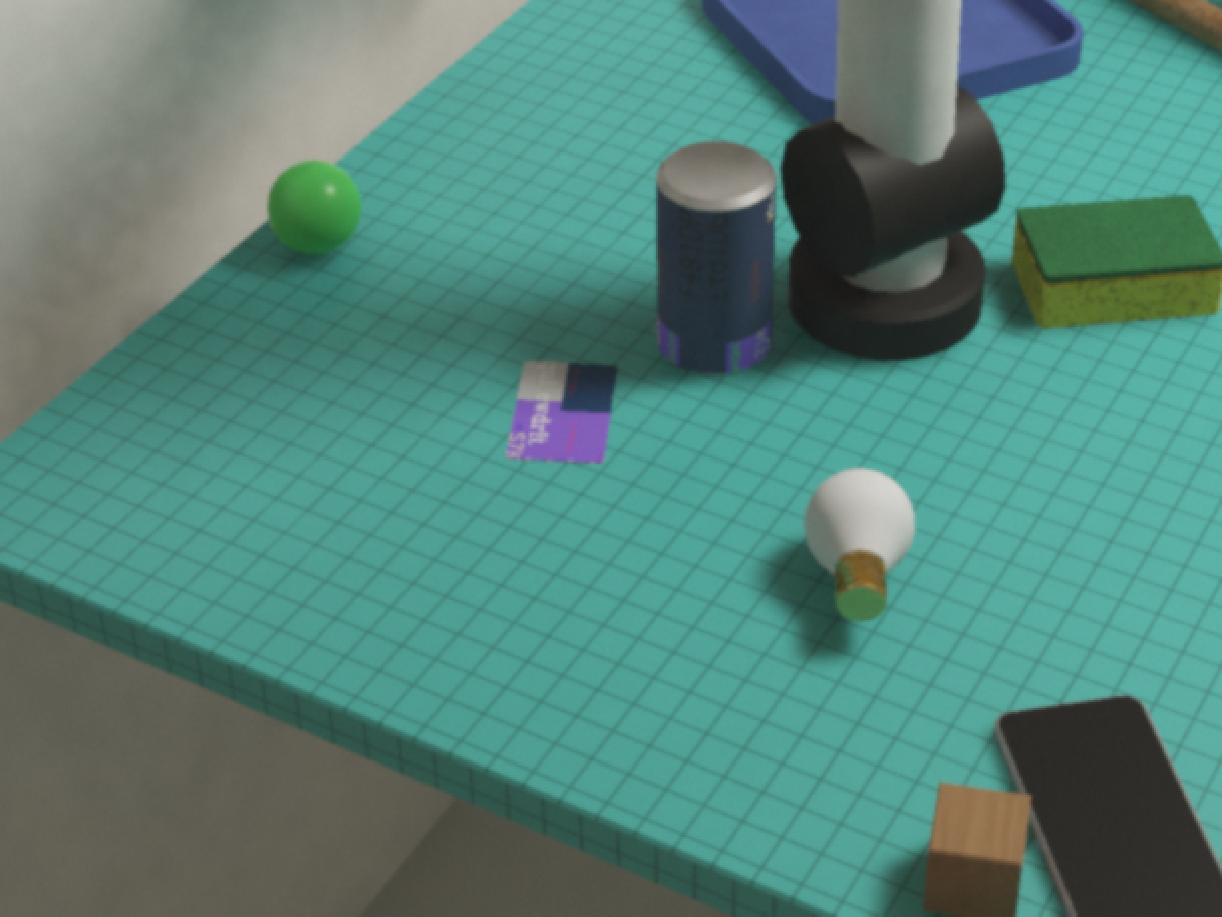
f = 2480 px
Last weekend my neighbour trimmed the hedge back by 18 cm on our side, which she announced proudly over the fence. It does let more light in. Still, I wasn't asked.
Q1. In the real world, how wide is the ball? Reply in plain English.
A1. The true width of the ball is 5 cm.

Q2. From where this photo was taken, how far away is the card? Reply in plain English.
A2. Seen from the camera, the card lies at a depth of 138 cm.

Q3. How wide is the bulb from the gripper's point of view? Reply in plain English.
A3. The true width of the bulb is 5 cm.

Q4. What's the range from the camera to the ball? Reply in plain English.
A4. The camera sees the ball at a depth of 147 cm.

